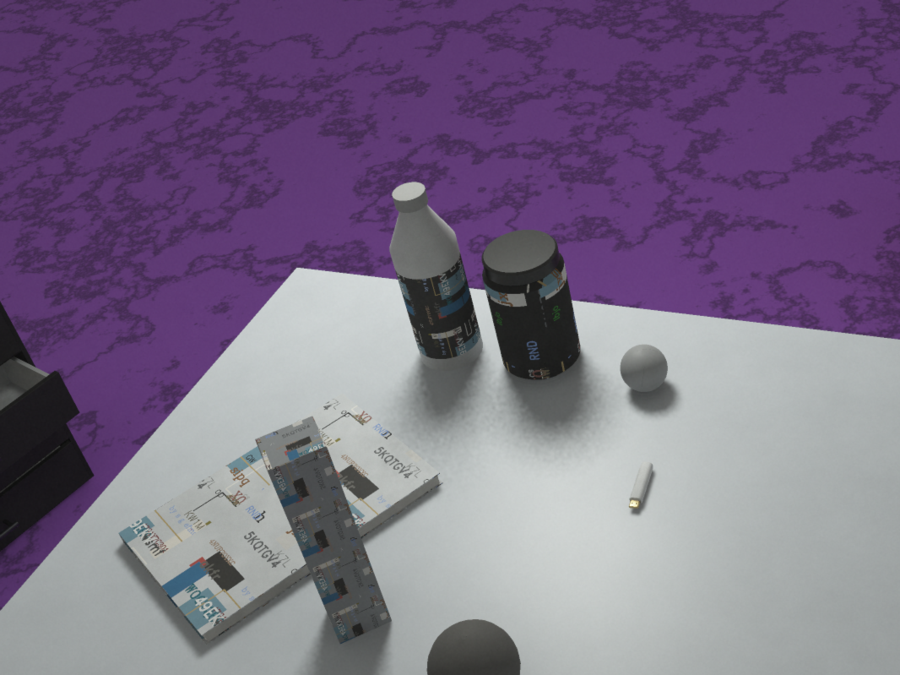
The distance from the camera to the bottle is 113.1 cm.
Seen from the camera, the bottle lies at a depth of 113.1 cm.
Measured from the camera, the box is 89.5 cm away.
